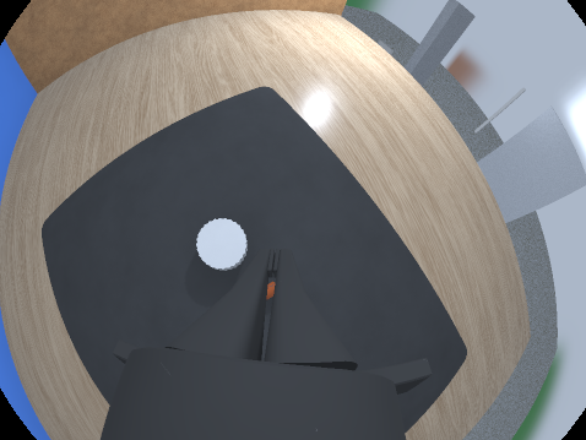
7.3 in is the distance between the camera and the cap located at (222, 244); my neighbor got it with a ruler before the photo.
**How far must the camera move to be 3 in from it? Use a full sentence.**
That comes to 4.3 in.

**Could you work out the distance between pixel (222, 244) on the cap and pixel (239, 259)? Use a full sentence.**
Measured point to point, pixel (222, 244) on the cap and pixel (239, 259) are 0.8 in apart.

